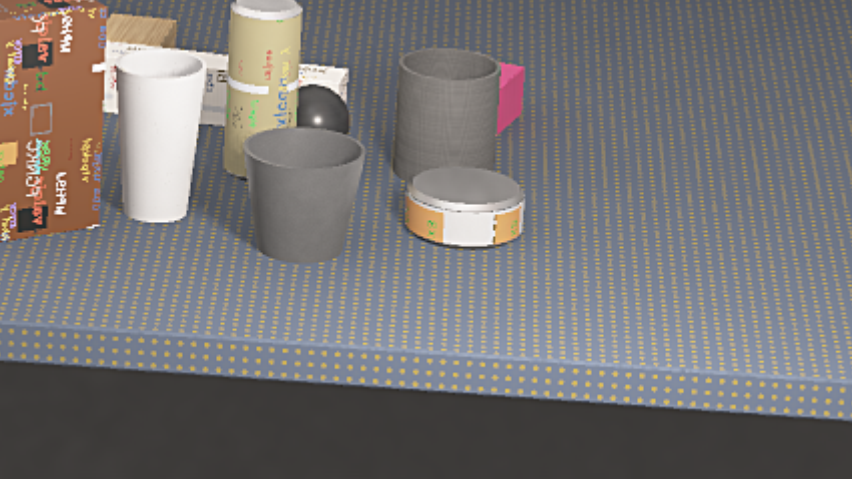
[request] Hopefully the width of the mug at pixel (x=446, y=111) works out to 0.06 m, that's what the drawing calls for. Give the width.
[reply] 0.07 m
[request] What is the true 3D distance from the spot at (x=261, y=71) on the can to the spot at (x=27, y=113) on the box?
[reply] 0.21 m
